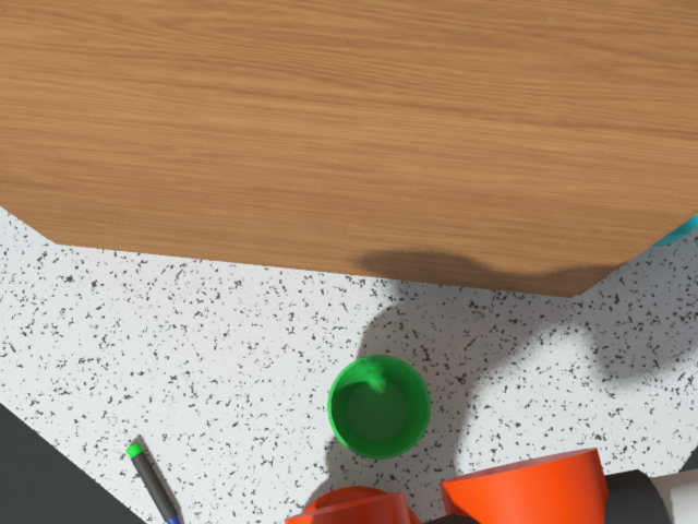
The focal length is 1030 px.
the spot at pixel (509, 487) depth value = 58 cm.
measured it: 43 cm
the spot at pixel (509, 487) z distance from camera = 43 cm.
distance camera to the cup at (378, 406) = 70 cm.
